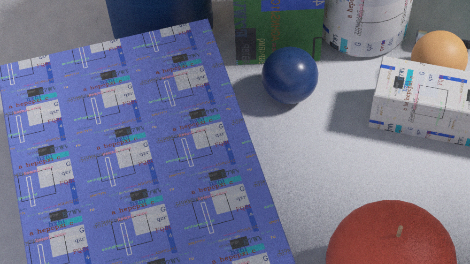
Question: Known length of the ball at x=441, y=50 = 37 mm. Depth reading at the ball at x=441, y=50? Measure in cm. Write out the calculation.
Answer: Physical size = 3.7 cm (as stated)
Edges: (415, 43), (467, 52)
Size in the image = √((467 - 415)² + (52 - 43)²) = 53 px
Focal length ≈ 820 px
Depth = focal length × physical size / size in the image = 820 × 3.7 / 53 = 57.2 cm
